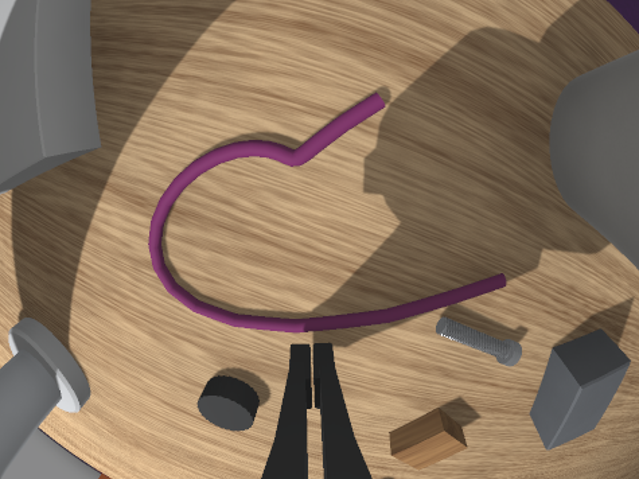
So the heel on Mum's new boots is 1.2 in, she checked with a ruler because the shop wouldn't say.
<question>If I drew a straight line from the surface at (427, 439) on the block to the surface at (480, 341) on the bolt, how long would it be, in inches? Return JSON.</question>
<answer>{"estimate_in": 2.5}</answer>
